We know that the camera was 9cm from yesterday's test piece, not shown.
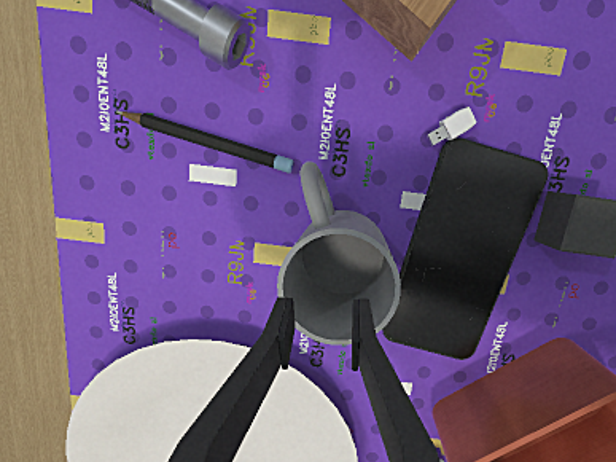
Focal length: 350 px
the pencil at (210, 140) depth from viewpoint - 25cm
